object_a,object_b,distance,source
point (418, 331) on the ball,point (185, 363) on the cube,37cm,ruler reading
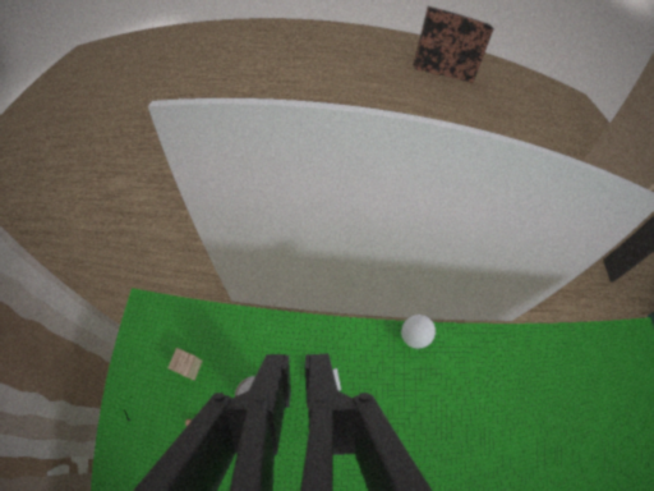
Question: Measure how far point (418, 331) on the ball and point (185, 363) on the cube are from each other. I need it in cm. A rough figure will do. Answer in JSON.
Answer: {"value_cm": 37}

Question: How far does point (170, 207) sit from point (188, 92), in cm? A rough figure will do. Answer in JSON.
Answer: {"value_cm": 132}

